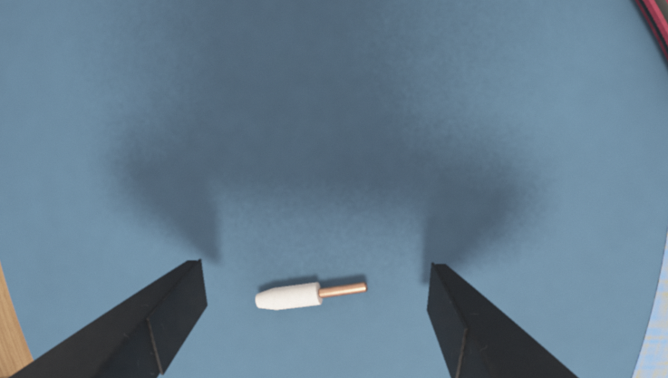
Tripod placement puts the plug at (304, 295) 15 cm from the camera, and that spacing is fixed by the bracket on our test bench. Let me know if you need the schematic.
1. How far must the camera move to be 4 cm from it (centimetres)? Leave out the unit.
11
